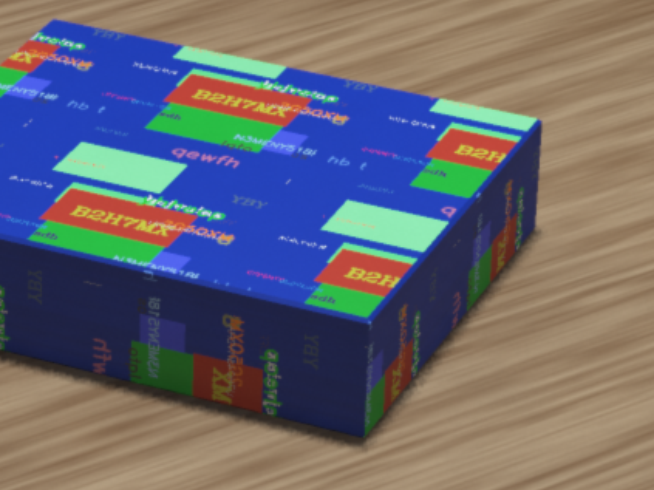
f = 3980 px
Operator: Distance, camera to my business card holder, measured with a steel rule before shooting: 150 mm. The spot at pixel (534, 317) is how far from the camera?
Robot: 791 mm
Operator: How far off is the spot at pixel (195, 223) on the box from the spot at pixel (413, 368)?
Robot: 50 mm
